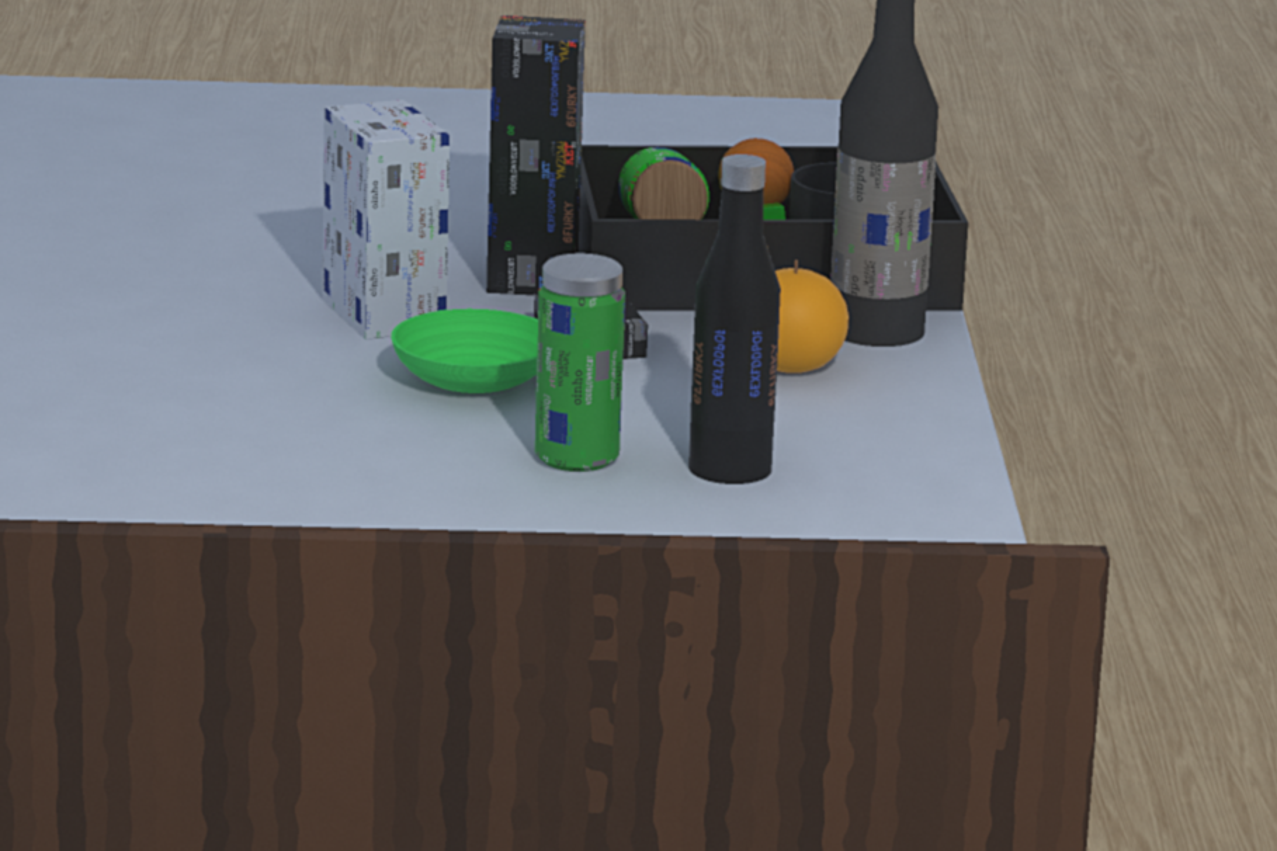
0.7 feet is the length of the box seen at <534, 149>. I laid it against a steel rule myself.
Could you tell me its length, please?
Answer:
I'll go with the given 0.7 feet.
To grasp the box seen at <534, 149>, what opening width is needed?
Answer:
0.2 feet wide.
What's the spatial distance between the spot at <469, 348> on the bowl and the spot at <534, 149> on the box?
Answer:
0.6 feet
